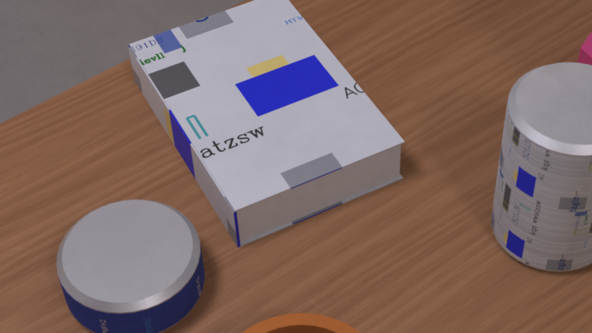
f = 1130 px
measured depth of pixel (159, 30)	2148 mm
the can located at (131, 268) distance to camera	653 mm
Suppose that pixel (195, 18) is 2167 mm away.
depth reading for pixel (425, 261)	692 mm
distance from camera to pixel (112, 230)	672 mm
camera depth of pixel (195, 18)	2167 mm
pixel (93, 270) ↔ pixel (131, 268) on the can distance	22 mm
